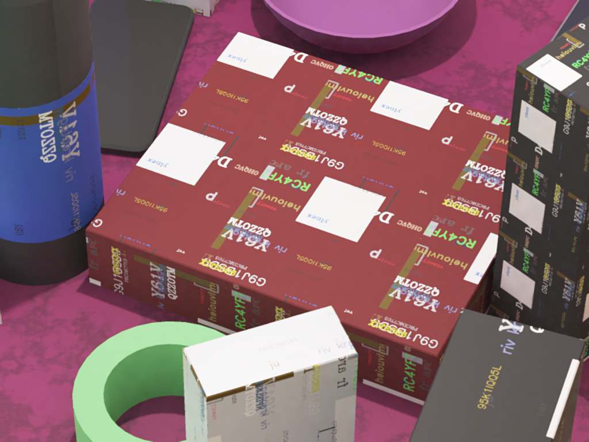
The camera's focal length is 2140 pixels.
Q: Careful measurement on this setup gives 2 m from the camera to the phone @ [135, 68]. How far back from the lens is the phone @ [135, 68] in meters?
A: 2 m
